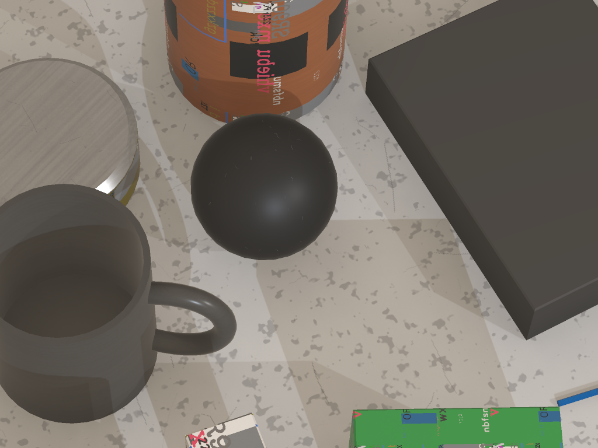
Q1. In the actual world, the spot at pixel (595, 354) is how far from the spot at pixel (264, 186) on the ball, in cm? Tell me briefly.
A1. Just about 17.1 cm.

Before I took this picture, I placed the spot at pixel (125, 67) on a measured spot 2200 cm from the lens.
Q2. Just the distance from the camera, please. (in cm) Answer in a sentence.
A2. I think there's been a mix-up: it looks like 102.3 cm, not 2200 cm.

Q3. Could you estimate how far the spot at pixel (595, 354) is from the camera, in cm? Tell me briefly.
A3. Estimated at 95.7 cm.

